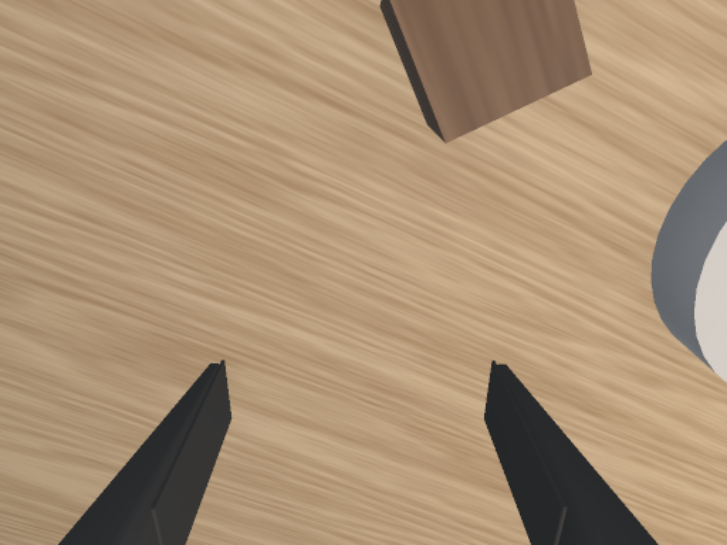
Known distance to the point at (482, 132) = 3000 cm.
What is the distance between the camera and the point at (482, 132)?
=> About 14.6 cm, going by the photo. Is 3000 cm a typo?
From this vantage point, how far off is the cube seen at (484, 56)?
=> 10.4 cm
